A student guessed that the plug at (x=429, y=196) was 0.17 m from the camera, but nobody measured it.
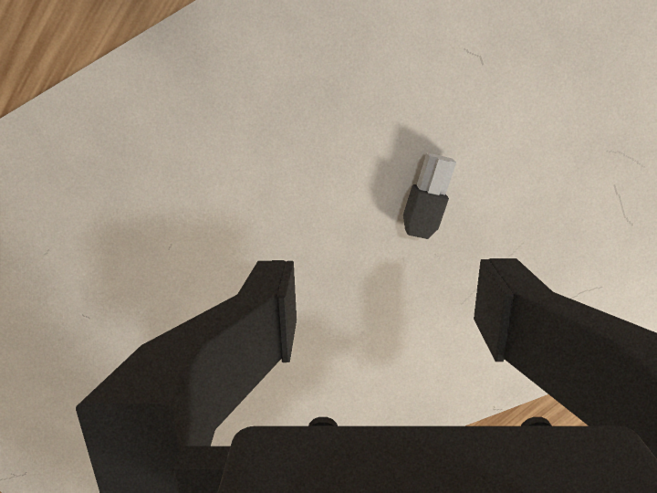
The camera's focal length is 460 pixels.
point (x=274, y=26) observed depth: 0.18 m
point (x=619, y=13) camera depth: 0.18 m
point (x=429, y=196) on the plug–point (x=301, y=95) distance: 0.07 m
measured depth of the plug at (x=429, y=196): 0.2 m
